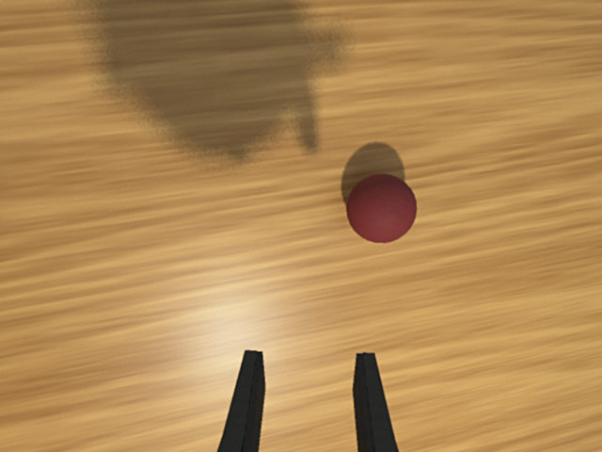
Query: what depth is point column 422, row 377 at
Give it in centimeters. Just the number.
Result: 28.4
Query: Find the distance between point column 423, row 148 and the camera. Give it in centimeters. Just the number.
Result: 24.8
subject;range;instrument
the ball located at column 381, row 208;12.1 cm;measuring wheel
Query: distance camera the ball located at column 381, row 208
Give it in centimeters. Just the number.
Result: 12.1
